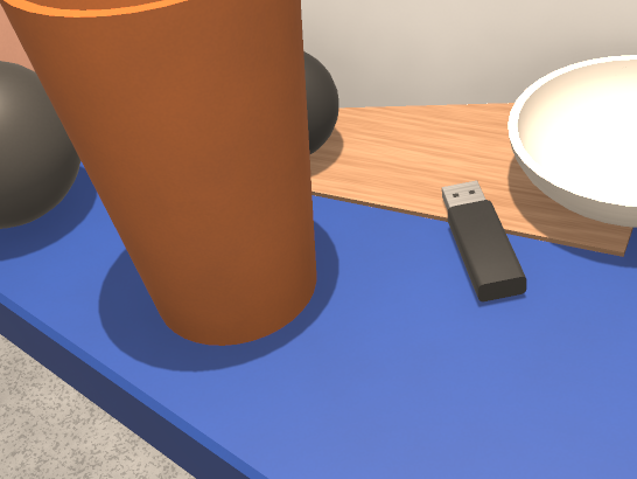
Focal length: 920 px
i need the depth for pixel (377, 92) Approx. 34.5cm
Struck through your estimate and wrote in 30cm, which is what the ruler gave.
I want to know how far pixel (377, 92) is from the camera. 30cm
